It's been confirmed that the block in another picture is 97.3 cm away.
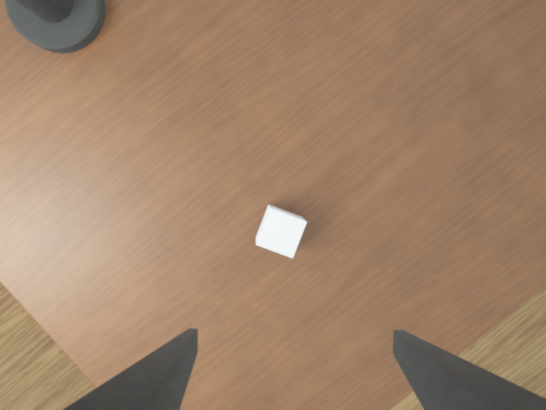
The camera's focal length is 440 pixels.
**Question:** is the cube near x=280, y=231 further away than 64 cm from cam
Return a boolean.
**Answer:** False

